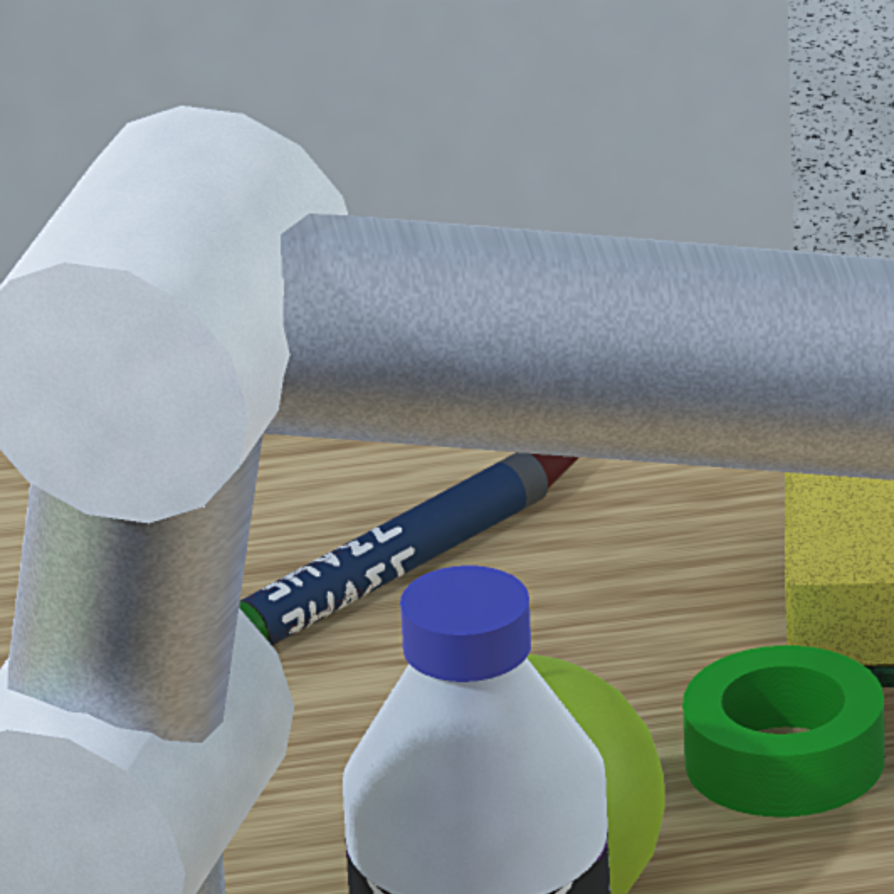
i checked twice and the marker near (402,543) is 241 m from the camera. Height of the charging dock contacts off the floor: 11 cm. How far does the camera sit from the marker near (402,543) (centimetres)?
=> It looks closer to 241 cm, so I'd double-check that 241 m.
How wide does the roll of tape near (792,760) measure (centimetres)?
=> About 5 cm.
